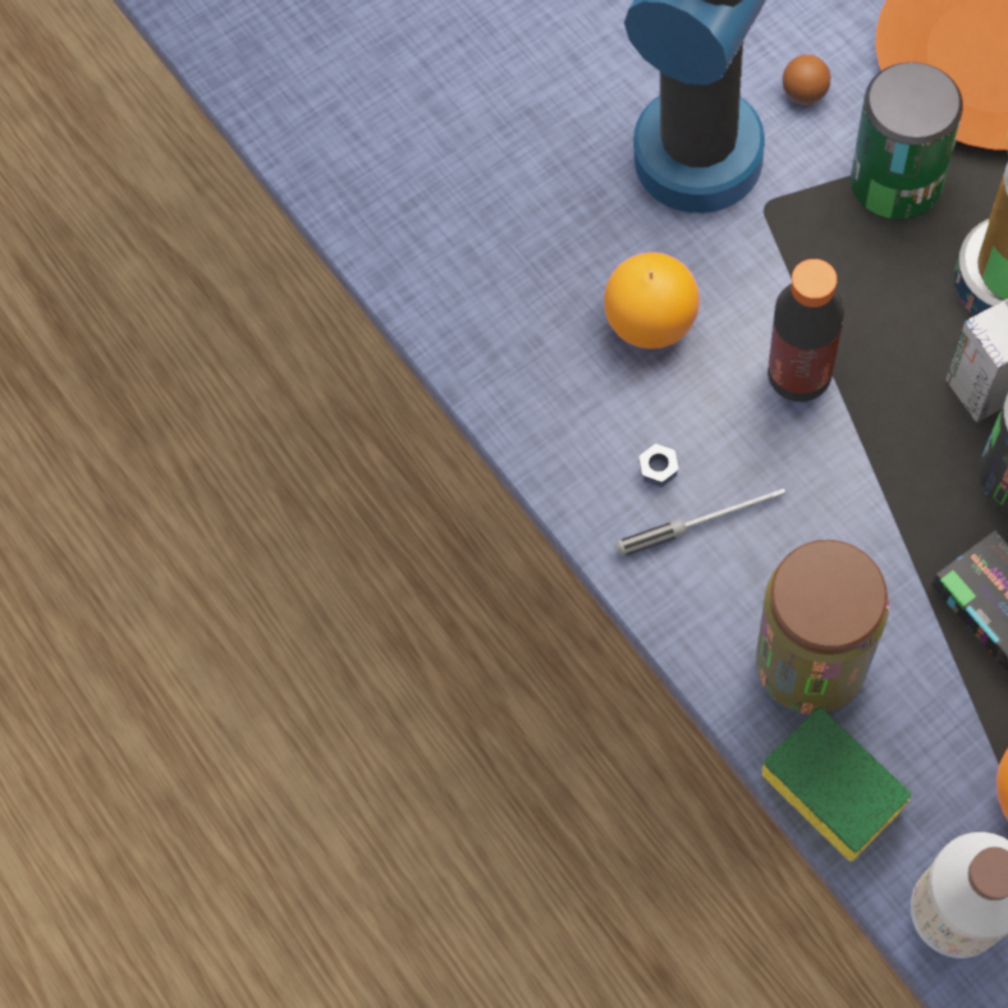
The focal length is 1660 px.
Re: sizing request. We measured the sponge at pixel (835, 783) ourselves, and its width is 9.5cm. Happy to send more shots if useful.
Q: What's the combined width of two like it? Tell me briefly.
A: That would be 19cm.
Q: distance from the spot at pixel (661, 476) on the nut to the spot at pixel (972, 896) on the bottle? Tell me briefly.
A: I get 43cm.
